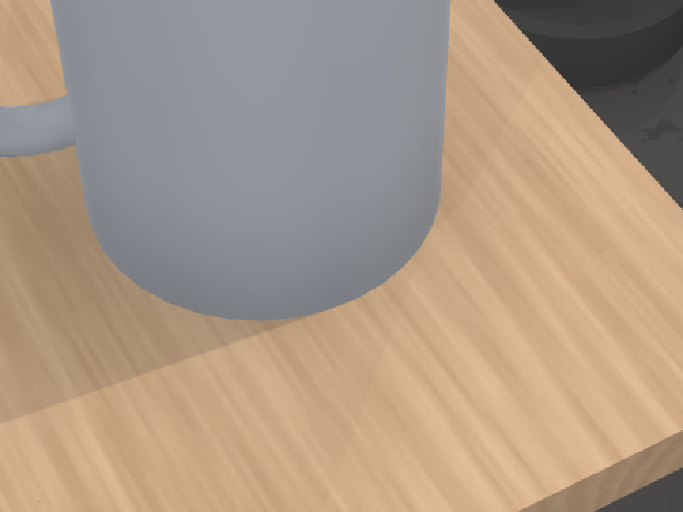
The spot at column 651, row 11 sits 711 millimeters from the camera.
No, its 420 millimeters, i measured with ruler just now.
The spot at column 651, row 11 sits 420 millimeters from the camera.
